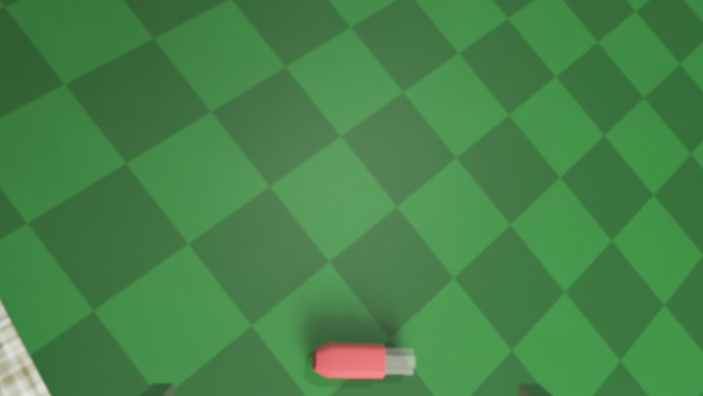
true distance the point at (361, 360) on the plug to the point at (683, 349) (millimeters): 197
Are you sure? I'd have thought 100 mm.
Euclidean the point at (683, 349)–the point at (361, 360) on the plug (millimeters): 197
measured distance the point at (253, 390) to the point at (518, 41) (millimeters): 253
